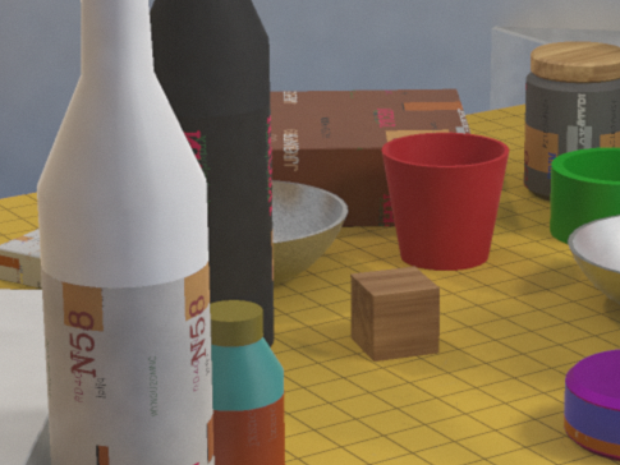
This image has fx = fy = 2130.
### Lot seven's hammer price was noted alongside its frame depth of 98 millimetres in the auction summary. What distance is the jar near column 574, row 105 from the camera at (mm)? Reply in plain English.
Somewhere near 1509 millimetres.

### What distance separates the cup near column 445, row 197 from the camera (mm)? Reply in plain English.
1377 millimetres, roughly.

